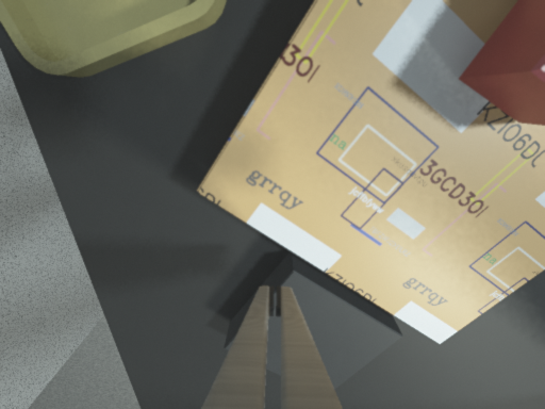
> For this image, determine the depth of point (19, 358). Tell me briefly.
Close to 38.8 cm.
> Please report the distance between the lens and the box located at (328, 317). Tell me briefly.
16.4 cm from the camera.
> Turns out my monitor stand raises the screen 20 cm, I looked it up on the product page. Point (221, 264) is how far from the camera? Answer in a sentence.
Point (221, 264) sits about 17.9 cm away.
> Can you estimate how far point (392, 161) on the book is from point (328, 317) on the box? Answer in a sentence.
It's about 10.7 cm.
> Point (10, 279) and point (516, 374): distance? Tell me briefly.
Looks like 61.9 cm.
